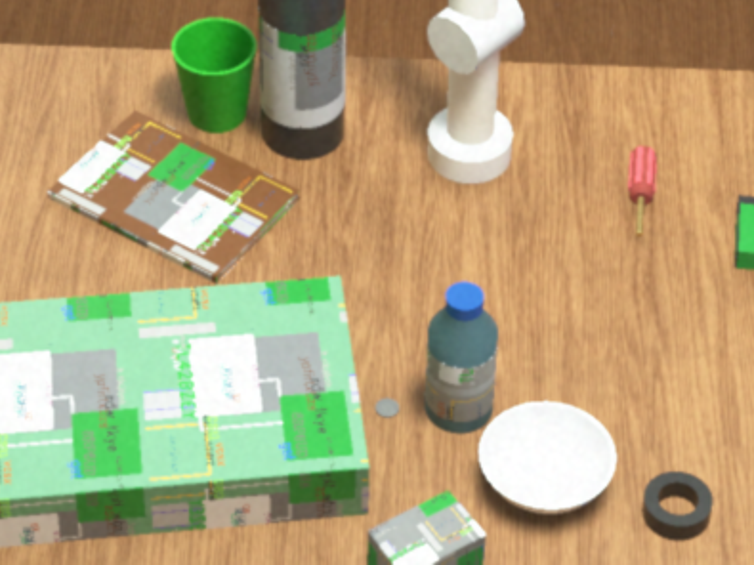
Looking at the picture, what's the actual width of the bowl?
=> 0.3 ft.
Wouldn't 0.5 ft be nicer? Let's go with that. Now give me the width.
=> 0.3 ft.
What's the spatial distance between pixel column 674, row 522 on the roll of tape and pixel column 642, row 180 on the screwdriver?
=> 1.2 ft.
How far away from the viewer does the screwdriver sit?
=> 7.5 ft.
